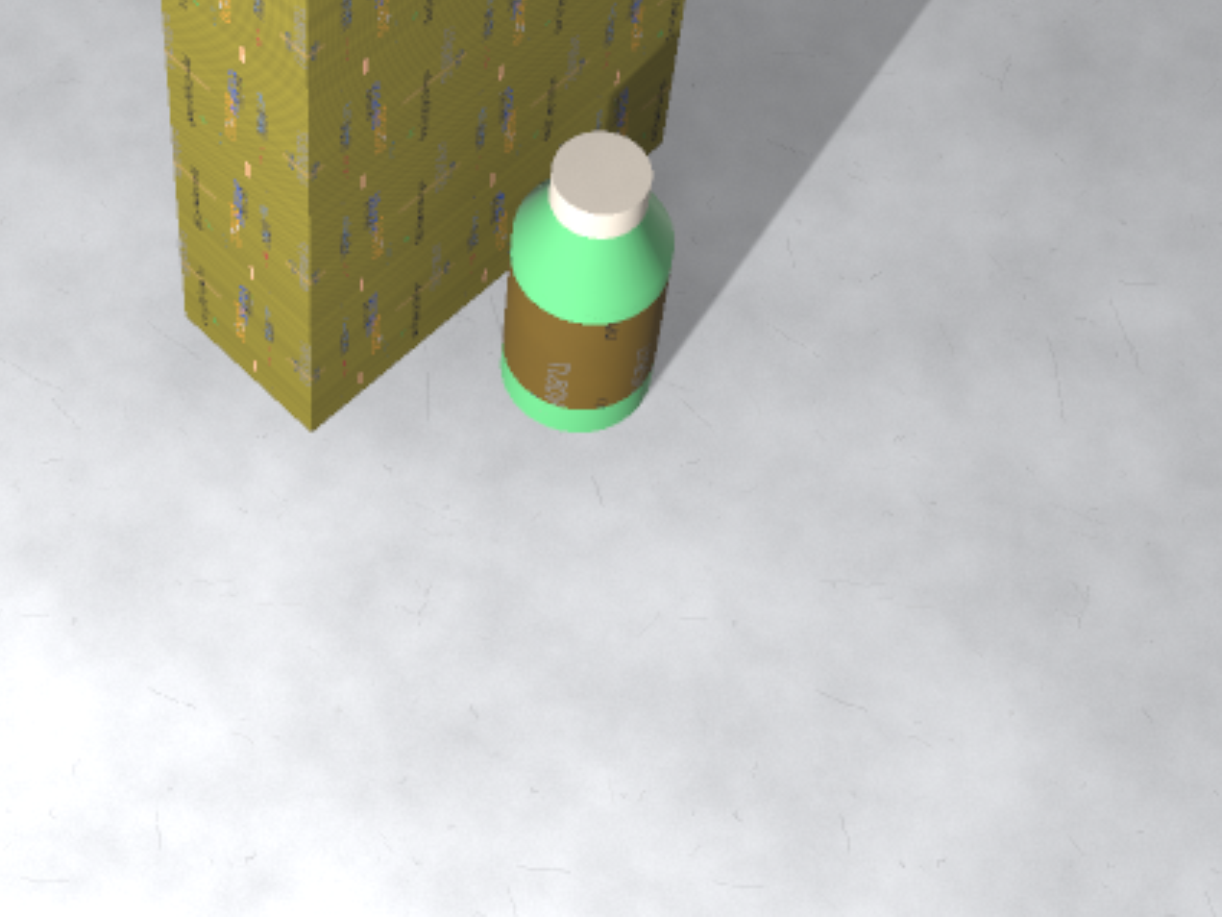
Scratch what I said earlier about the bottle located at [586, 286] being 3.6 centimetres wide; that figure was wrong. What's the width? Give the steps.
Distance ~ 92.7 cm
Edge pixels: (508, 273), (665, 291)
Span in pixels = sqrt((665 - 508)**2 + (291 - 273)**2) = 158 px
Focal length ~ 3030 px
Physical span = distance * span in pixels / focal length = 92.7 * 158 / 3030 = 4.8 cm
